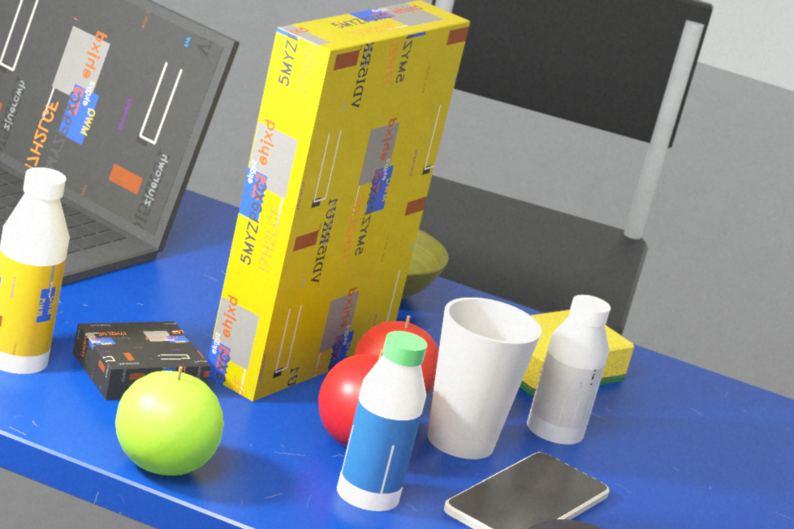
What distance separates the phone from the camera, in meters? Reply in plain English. 1.64 metres.
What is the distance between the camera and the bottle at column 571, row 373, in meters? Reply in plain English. The depth is 1.72 metres.
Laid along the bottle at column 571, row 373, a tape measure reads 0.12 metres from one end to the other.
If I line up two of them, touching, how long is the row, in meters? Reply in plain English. It works out to 0.24 metres.
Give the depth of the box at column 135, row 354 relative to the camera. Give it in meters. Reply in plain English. 1.64 metres from the camera.
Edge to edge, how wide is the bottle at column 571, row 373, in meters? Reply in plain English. 0.05 metres wide.
